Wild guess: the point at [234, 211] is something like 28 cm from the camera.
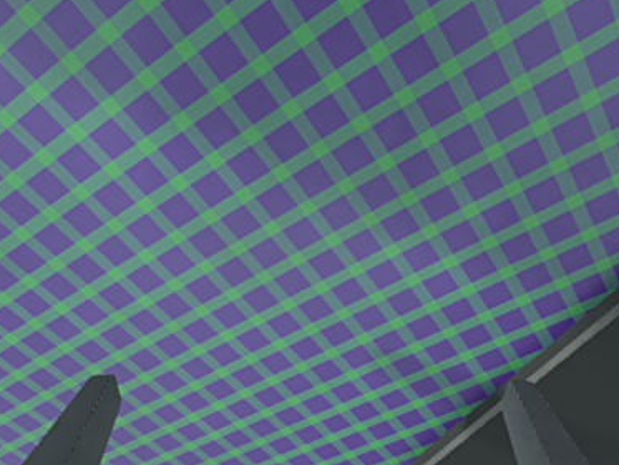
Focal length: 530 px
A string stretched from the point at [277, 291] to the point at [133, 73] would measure 7 cm.
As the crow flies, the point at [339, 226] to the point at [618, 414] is 12 cm.
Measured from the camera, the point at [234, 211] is 15 cm away.
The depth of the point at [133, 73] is 13 cm.
